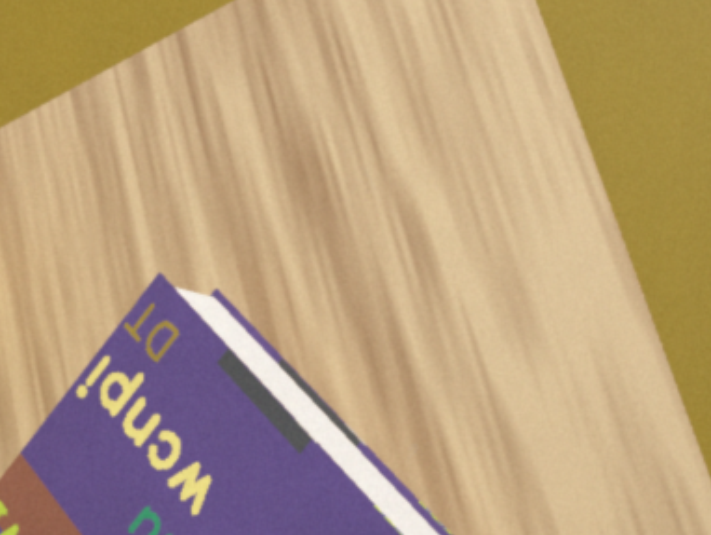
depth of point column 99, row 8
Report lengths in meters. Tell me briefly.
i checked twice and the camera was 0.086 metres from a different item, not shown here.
Approximately 0.305 metres.
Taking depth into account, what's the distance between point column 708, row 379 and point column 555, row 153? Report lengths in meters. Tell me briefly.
0.062 metres
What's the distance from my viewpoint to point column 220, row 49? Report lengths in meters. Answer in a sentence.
I'd say 0.28 metres.
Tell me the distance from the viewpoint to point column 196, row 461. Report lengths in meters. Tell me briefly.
Approximately 0.231 metres.
